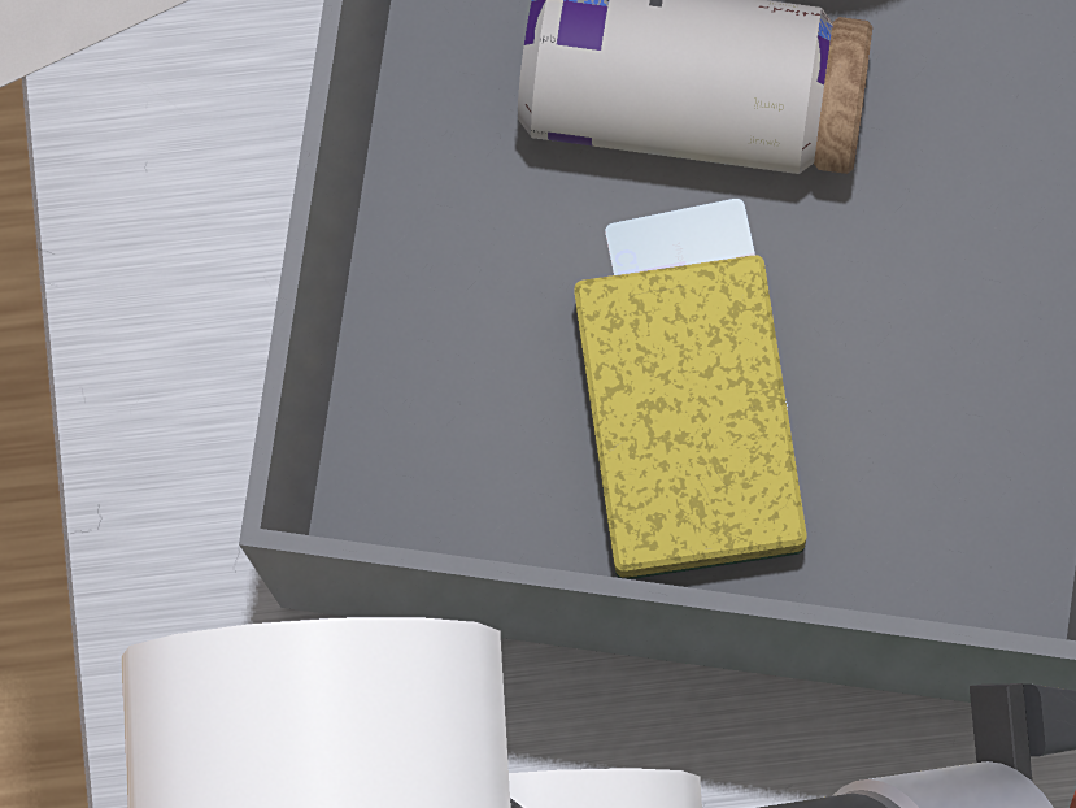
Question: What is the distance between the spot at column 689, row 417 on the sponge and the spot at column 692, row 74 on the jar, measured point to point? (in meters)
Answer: ~0.13 m

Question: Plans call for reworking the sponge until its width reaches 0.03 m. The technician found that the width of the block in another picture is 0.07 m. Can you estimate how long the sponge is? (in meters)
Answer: ~0.11 m

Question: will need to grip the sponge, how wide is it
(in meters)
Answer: ~0.07 m

